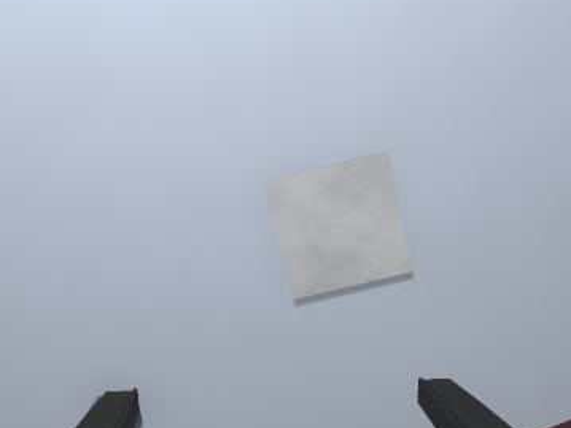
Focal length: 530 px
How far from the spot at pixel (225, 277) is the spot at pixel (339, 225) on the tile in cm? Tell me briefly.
Around 11 cm, point to point.

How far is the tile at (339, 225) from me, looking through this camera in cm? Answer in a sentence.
I'd say 44 cm.

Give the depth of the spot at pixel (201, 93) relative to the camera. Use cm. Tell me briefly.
Estimated at 42 cm.

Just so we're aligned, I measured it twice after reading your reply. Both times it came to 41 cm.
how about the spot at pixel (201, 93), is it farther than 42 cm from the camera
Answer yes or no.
no

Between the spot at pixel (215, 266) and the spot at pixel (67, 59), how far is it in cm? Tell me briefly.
20 cm

